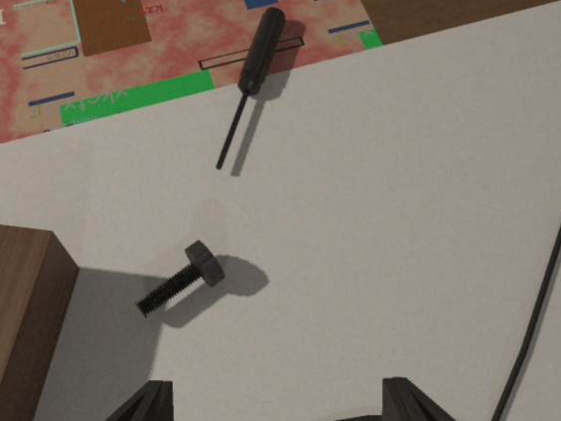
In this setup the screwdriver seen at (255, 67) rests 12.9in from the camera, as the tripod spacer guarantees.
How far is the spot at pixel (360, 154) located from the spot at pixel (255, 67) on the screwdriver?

2.8in

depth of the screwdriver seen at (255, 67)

The depth is 12.9in.

